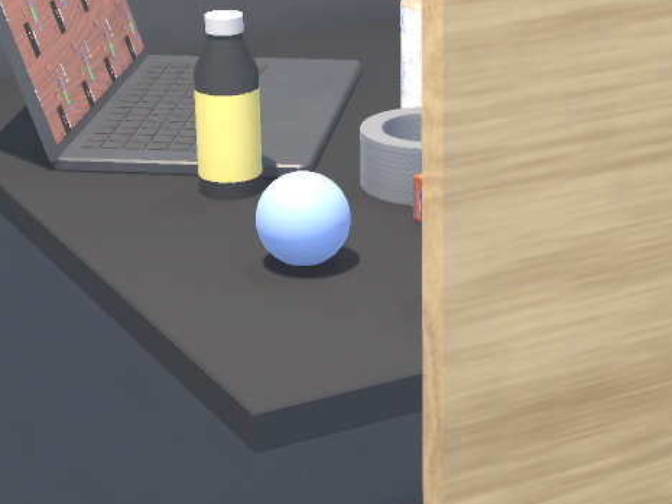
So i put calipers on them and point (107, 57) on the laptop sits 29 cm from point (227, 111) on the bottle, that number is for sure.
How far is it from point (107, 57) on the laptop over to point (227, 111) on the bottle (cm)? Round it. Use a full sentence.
From point (107, 57) on the laptop to point (227, 111) on the bottle it is 29 cm.
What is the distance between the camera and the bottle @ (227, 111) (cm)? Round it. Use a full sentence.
The camera depth at the bottle @ (227, 111) is 142 cm.
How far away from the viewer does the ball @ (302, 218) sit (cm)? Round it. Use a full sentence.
Measured from the camera, the ball @ (302, 218) is 128 cm away.
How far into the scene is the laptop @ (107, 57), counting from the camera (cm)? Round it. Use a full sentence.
Along the camera's viewing axis, the laptop @ (107, 57) is 168 cm out.
